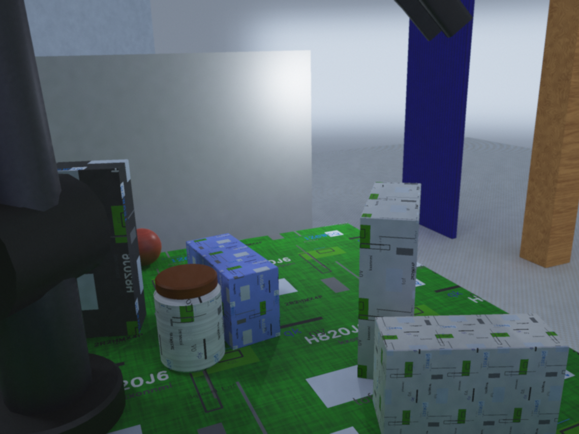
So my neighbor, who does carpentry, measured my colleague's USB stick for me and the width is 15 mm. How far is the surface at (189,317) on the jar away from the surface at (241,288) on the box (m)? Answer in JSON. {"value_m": 0.08}
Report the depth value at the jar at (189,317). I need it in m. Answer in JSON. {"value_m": 0.565}
